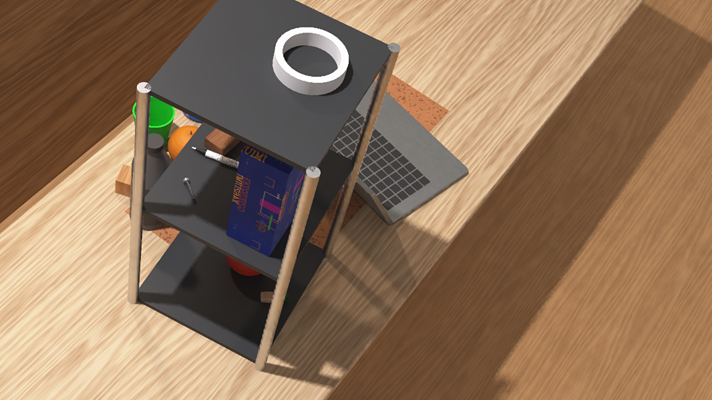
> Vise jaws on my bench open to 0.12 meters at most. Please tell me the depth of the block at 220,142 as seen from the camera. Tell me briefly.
1.54 meters from the camera.
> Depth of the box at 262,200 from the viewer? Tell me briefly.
It's about 1.37 meters away.
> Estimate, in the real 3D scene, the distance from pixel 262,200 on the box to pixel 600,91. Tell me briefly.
It's about 1.9 meters.
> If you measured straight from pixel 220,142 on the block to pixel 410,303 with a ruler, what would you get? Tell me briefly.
Roughly 1.07 meters.
